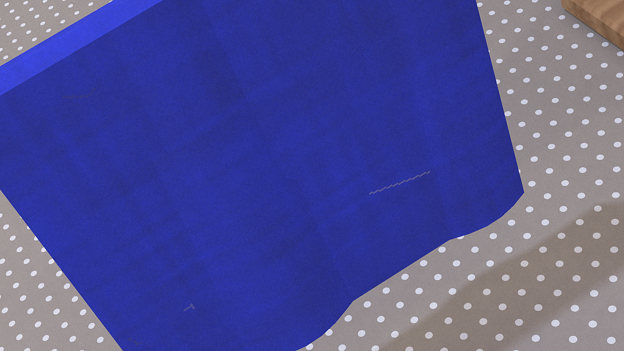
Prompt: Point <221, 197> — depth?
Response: 11.5 inches

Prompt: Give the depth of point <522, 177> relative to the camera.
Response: 15.8 inches

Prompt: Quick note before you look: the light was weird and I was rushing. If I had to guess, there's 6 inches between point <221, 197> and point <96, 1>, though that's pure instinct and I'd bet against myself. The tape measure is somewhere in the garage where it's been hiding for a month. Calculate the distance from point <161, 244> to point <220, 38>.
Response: 2.5 inches

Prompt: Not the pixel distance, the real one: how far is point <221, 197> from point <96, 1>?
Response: 11.7 inches

